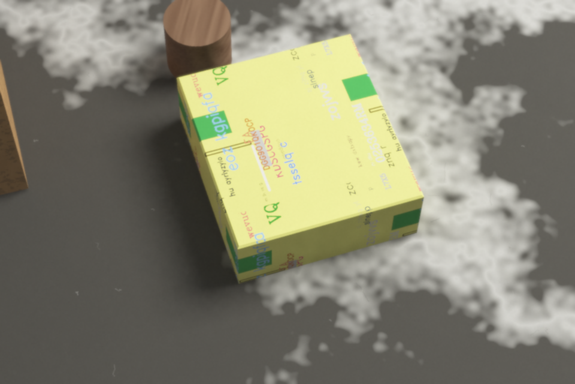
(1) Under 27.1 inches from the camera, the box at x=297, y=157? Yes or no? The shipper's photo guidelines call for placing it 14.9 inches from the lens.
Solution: yes
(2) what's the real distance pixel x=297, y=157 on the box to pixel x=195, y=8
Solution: 3.5 inches
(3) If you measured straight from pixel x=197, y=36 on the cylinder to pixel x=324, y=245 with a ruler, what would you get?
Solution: 4.2 inches
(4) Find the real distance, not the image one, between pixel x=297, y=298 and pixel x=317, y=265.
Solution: 0.7 inches
